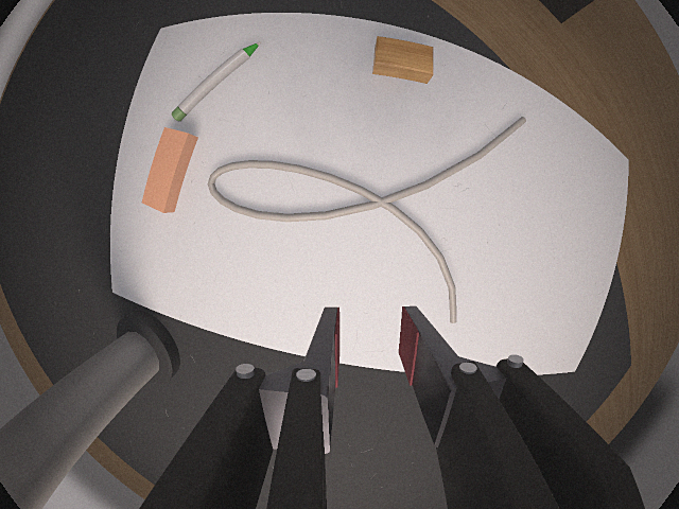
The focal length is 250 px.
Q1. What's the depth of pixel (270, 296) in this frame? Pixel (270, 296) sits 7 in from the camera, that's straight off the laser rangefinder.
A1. 7 in

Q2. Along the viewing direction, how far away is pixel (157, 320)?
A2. 7 in

